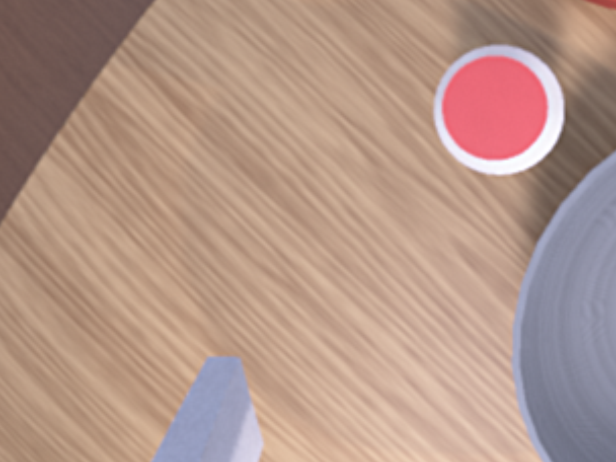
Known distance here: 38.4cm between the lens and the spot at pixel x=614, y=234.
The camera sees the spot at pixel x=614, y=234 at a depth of 38.4cm.
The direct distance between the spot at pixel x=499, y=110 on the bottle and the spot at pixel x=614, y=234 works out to 16.6cm.
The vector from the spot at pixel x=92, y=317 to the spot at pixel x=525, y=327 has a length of 29.1cm.
